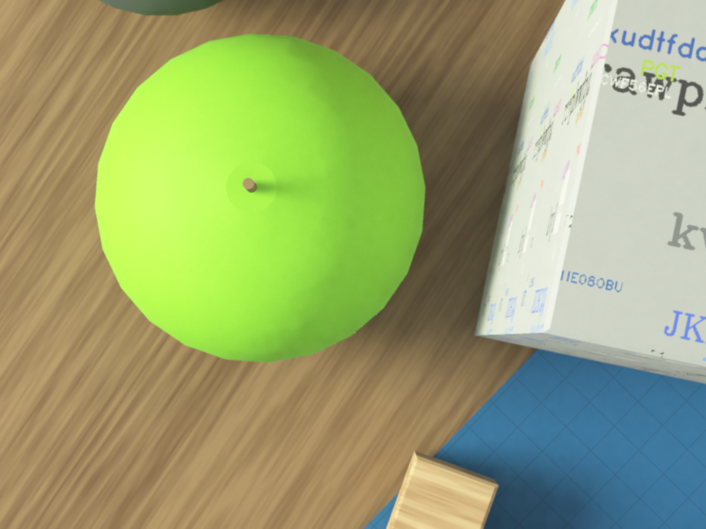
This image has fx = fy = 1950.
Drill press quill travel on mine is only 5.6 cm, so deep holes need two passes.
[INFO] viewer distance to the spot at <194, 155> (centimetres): 43.1
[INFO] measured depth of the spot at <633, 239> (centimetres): 28.5
